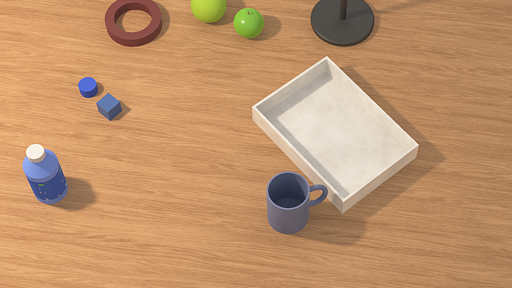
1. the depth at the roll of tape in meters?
2.04 m
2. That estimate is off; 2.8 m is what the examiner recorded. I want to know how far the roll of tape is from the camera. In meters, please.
2.8 m
